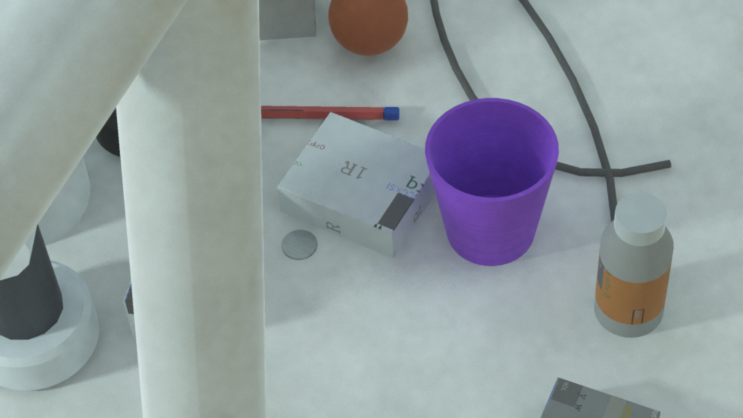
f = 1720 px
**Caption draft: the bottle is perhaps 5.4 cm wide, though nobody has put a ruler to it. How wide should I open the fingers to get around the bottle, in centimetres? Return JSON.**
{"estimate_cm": 4.3}

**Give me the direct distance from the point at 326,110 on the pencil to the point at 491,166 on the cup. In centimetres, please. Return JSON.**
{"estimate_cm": 13.3}

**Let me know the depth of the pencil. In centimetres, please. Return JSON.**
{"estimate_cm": 118.8}

